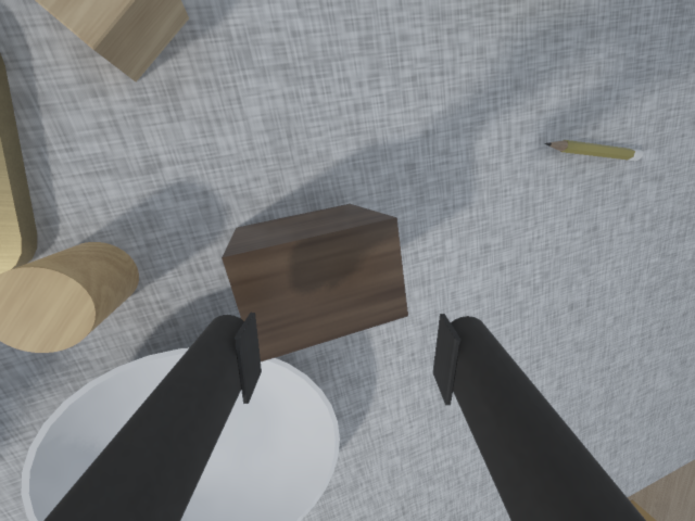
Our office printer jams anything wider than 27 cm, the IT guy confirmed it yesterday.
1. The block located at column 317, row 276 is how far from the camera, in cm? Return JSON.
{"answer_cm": 12}
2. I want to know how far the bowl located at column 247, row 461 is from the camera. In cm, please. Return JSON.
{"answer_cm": 21.3}
